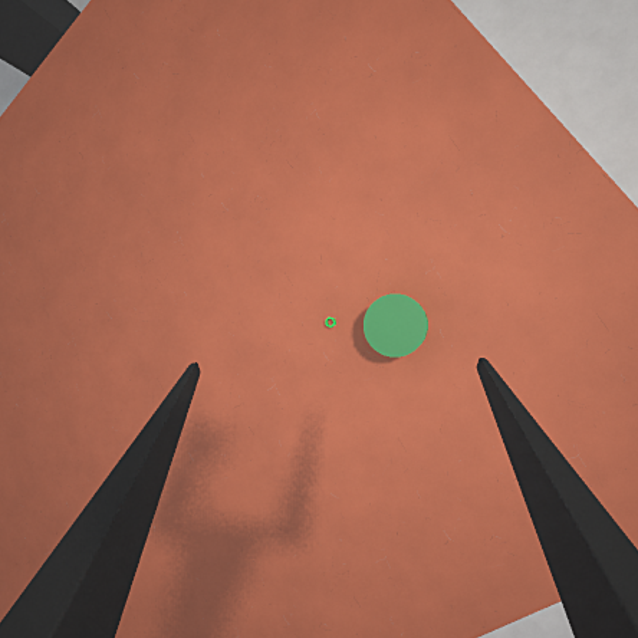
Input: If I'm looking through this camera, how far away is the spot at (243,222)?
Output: 0.399 m
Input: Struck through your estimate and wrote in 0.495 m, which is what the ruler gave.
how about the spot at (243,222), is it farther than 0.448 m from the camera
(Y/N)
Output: Y
